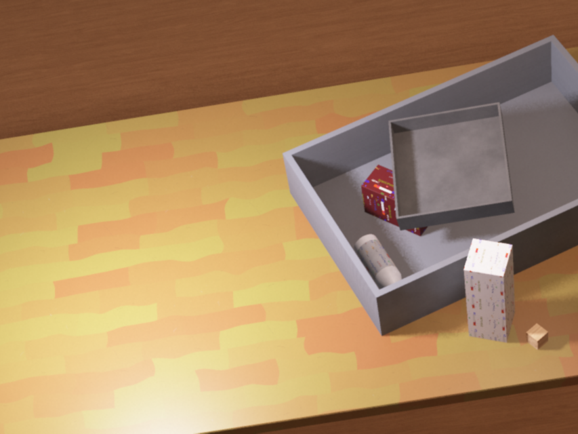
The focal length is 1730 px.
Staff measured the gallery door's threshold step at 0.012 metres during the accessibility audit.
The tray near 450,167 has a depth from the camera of 3.3 metres.
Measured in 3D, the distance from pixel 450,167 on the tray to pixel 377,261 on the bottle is 0.2 metres.
